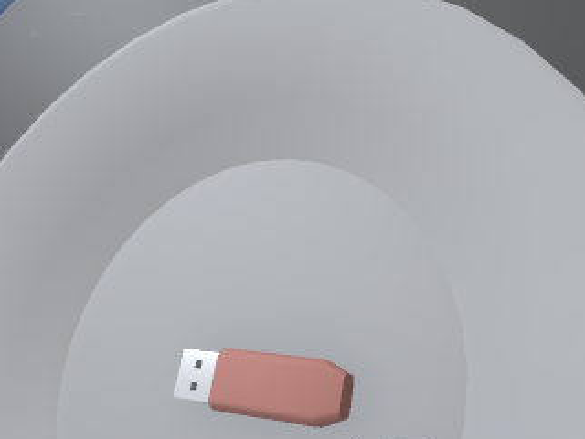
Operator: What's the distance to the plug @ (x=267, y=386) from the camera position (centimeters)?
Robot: About 14.9 centimetres.
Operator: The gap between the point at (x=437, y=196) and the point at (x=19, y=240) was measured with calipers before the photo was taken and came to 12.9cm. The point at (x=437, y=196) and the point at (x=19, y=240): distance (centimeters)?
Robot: 12.9 centimetres.
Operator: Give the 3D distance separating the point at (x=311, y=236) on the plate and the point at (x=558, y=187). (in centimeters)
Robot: About 6.5 centimetres.
